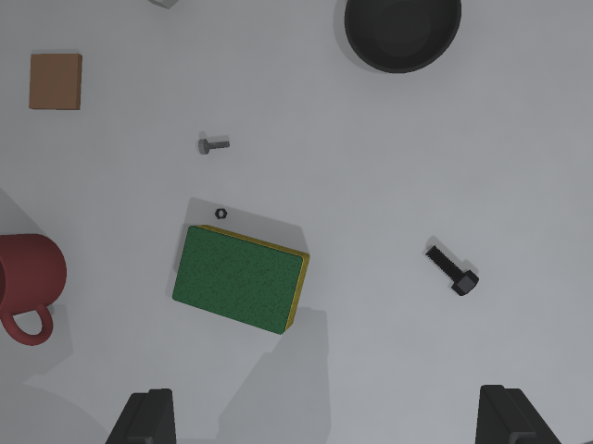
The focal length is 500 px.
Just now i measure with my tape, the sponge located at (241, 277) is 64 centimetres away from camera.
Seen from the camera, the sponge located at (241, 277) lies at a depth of 64 centimetres.
